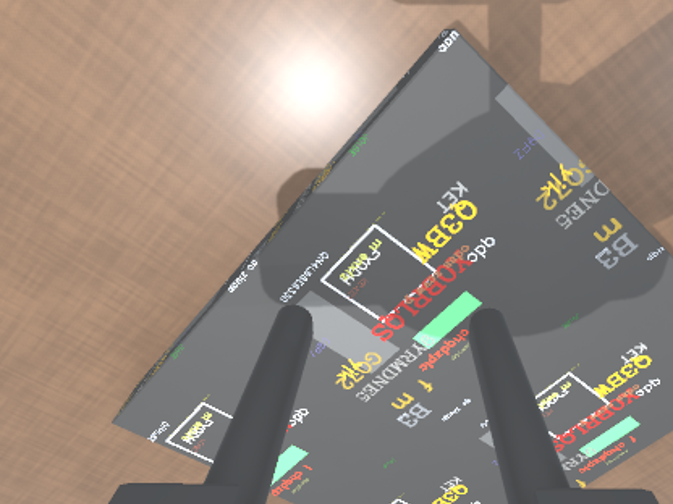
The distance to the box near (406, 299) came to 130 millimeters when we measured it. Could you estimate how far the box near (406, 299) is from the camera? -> 130 millimeters.
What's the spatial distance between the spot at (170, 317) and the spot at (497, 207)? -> Around 129 millimeters.
